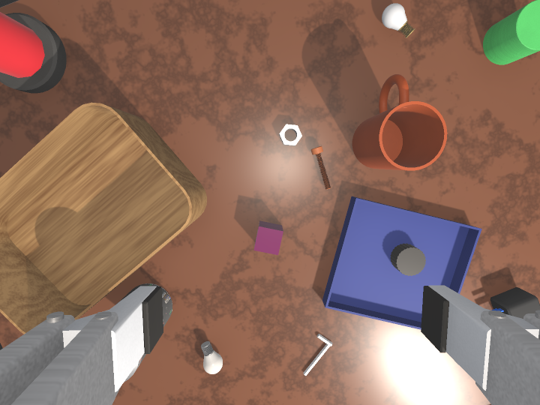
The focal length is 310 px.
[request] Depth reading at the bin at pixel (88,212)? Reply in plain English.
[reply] The z-distance from the camera to the bin at pixel (88,212) is 16.3 inches.
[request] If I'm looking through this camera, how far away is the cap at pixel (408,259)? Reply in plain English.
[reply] The depth at the cap at pixel (408,259) is 15.9 inches.
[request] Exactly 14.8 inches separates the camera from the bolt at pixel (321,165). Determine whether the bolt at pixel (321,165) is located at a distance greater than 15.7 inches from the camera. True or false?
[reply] false
